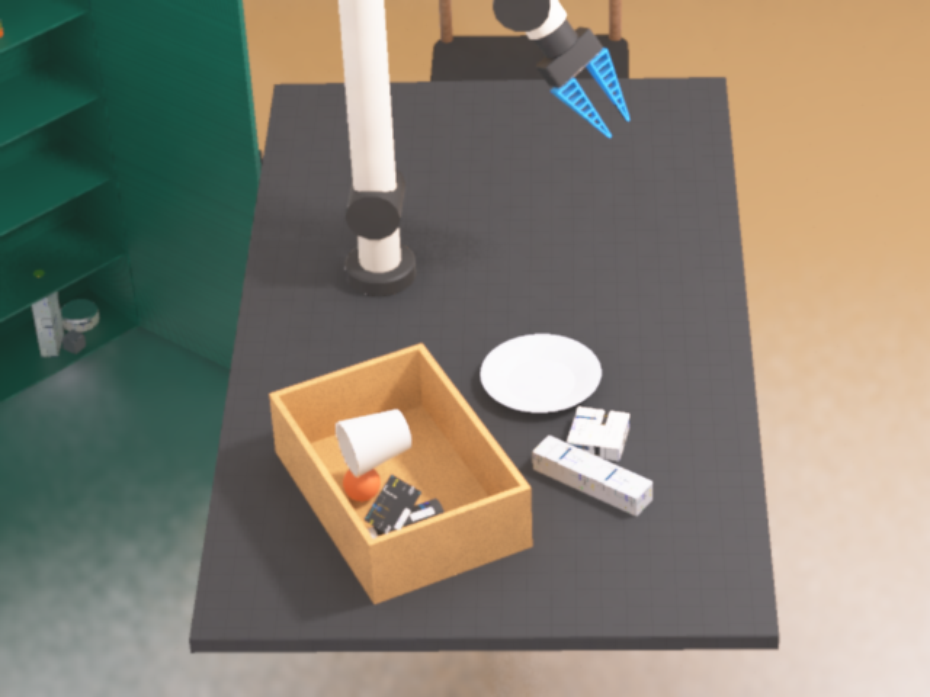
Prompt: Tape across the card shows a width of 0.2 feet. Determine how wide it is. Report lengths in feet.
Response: 0.2

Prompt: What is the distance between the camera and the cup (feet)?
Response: 13.9

